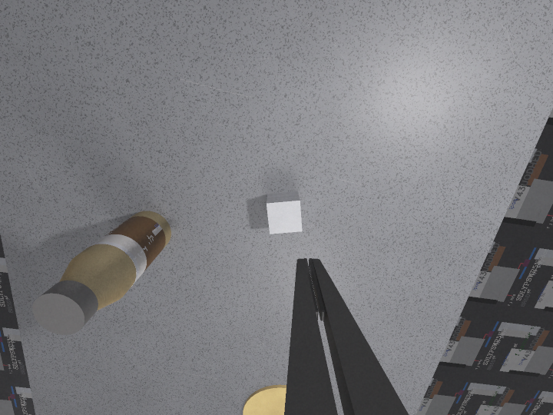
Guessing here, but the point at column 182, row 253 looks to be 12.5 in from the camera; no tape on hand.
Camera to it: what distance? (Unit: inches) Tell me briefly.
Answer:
The point at column 182, row 253 sits about 11.3 in away.
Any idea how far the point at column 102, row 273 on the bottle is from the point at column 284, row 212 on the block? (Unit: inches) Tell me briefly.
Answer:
Roughly 5.5 in.
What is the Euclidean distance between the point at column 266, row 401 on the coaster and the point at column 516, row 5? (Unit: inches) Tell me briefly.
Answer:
Straight line: 18.5 in.
